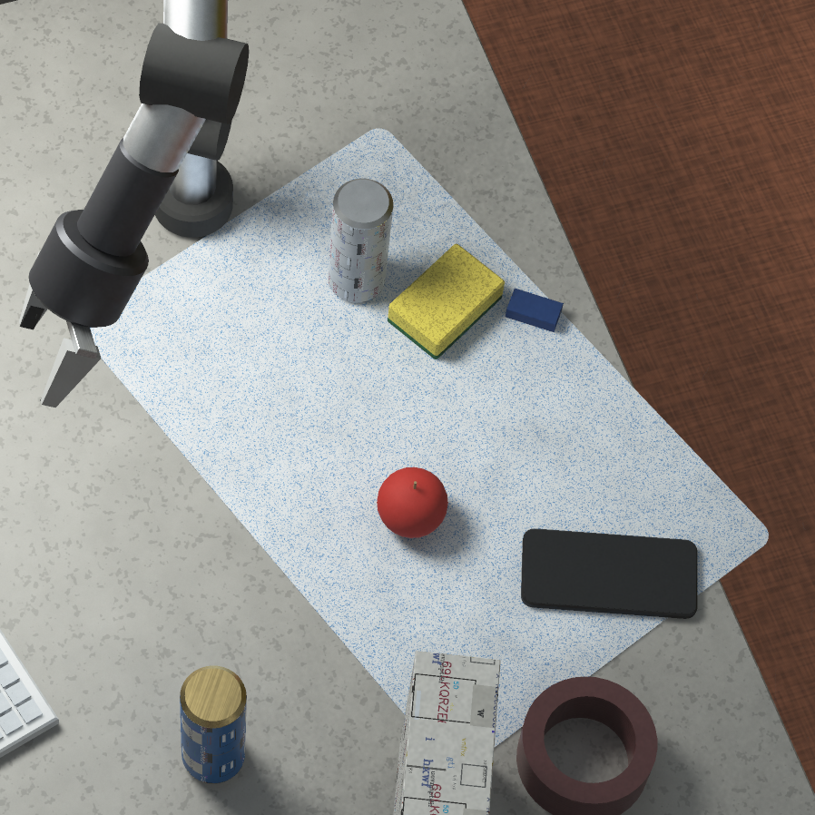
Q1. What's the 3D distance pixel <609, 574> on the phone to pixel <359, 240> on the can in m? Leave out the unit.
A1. 0.36

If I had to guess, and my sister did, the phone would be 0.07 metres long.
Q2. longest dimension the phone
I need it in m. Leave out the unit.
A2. 0.15

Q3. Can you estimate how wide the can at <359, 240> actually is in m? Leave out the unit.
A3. 0.05

